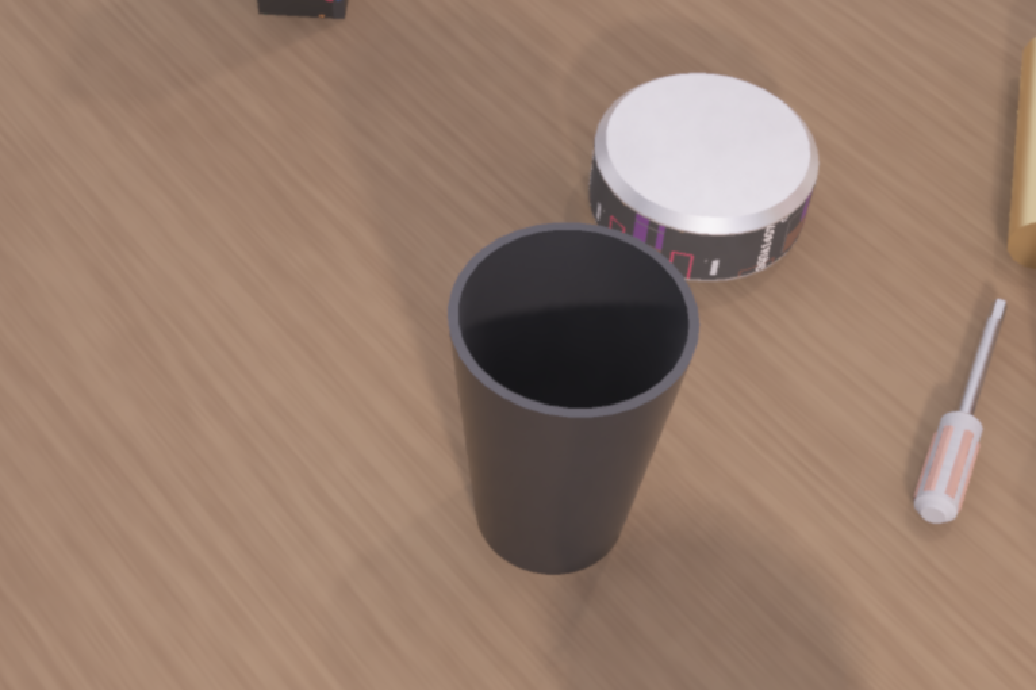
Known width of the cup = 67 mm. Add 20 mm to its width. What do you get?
87 mm

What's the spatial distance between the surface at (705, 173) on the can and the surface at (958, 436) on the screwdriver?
133 mm

